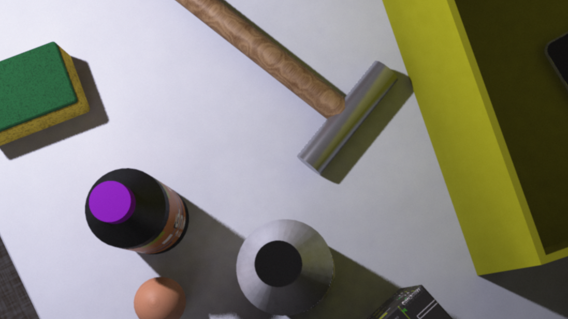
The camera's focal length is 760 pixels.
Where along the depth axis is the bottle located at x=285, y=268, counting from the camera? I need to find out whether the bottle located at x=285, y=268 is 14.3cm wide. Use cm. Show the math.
Physical size ~ 6.8 cm
Edge pixels: (239, 285), (329, 249)
Size in pixels = sqrt((329 - 239)**2 + (285 - 249)**2) = 97 px
Distance from the camera = focal length * physical size / size in pixels = 760 * 6.8 / 97 = 53.3 cm
